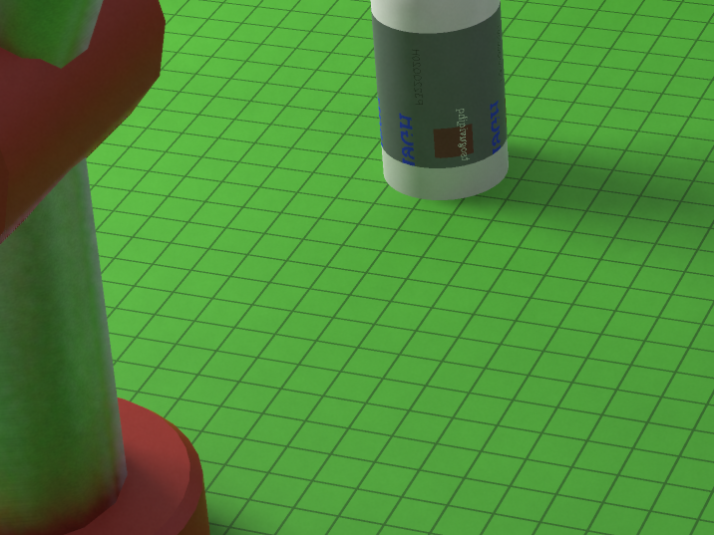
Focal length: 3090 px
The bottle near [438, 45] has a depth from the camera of 48.1 in.
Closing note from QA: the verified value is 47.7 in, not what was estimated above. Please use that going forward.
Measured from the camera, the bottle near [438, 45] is 47.7 in away.
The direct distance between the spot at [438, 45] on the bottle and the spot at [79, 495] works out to 11.3 in.
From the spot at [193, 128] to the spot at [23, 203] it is 15.7 in.
